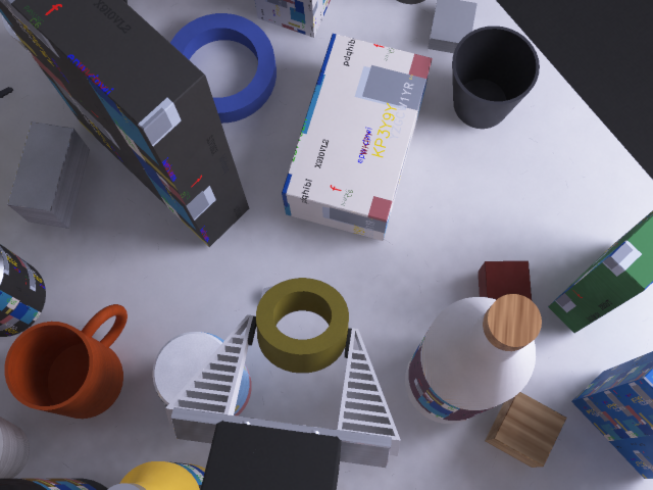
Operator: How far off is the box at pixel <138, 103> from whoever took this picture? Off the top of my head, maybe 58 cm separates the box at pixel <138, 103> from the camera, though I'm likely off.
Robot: Depth: 52.9 cm.
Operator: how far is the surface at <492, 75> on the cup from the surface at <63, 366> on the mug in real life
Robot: The distance is about 49.4 cm.
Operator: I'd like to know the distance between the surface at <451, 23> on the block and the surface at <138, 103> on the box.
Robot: Around 40.7 cm, point to point.
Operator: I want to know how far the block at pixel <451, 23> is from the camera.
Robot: Somewhere near 82.8 cm.
